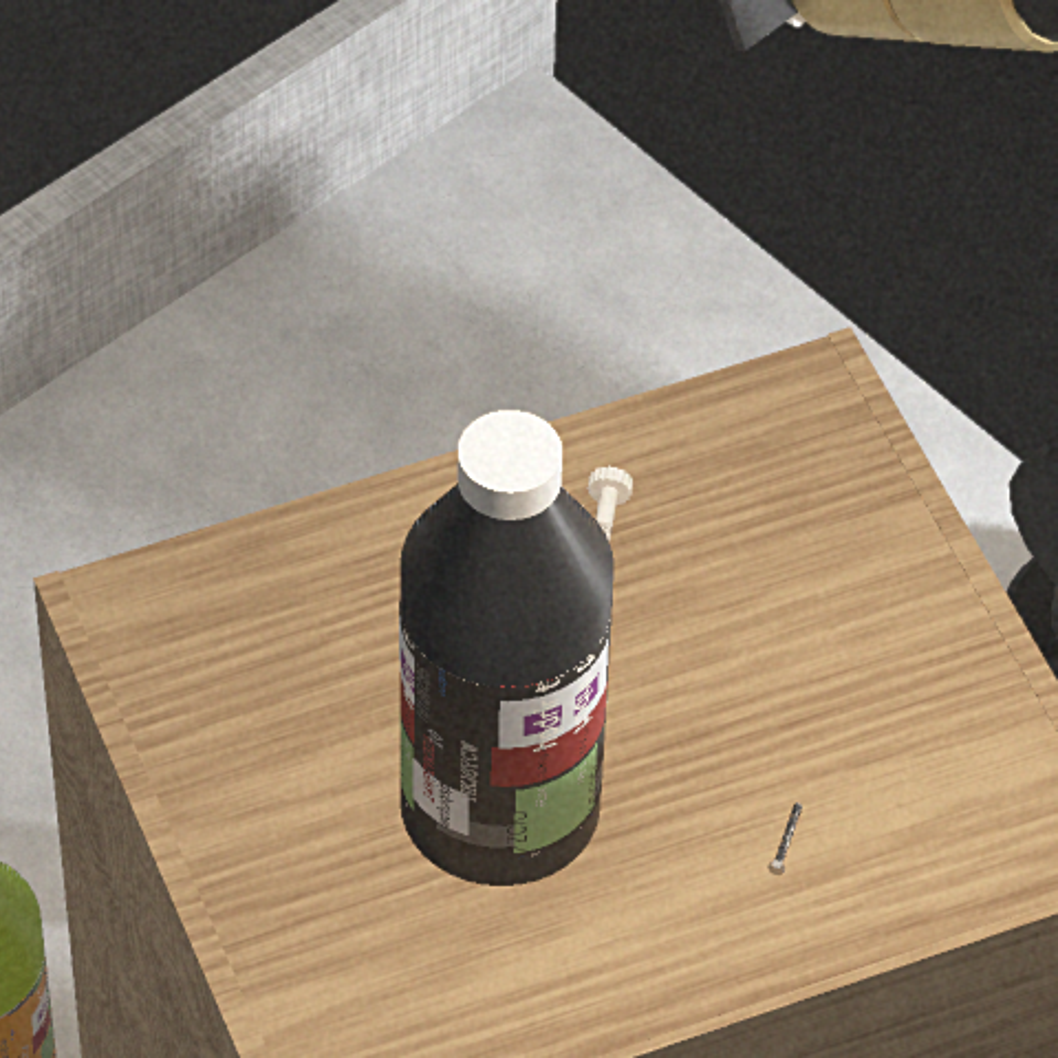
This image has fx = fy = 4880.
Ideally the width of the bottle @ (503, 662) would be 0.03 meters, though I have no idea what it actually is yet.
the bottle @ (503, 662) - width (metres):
0.06
